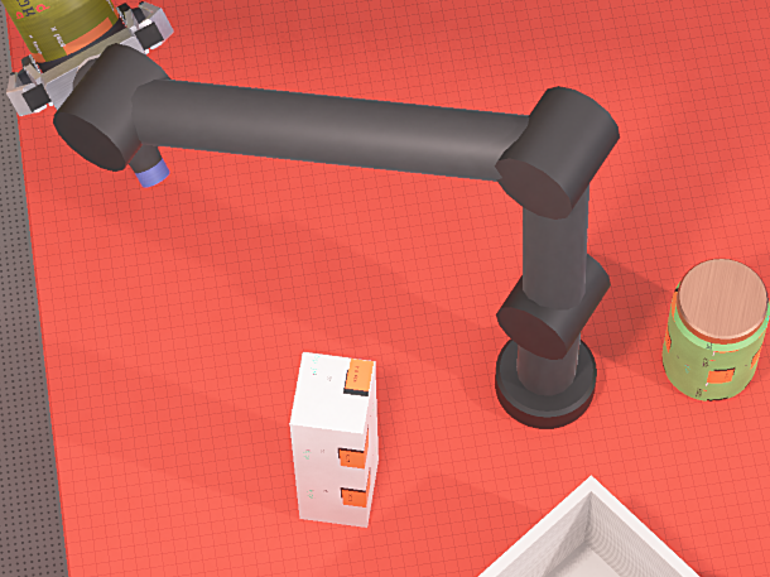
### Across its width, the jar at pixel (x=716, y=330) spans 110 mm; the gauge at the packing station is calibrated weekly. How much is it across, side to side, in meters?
0.11

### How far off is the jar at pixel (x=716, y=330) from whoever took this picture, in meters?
2.98

